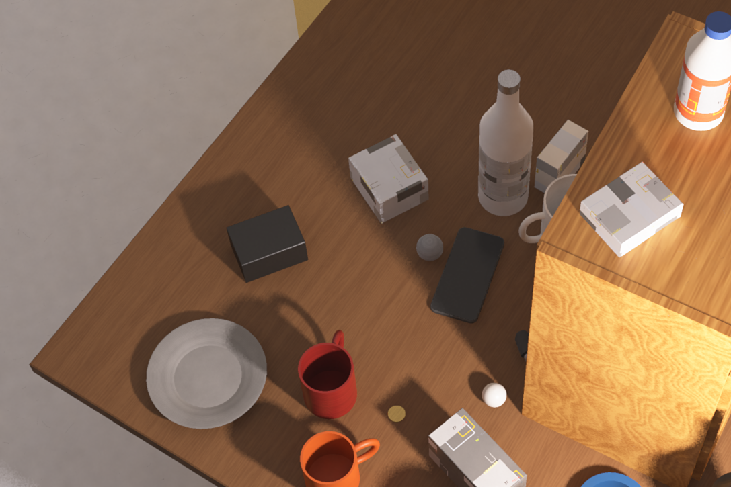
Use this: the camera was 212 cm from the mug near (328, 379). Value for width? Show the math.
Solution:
Distance: about 212.0 cm (given)
Edges: (300, 382), (354, 370)
Apparent size = sqrt((354 - 300)^2 + (382 - 370)^2) = 55 px
Focal length: about 1510 px
Real size = distance * apparent size / focal length = 212.0 * 55 / 1510 = 7.7 cm
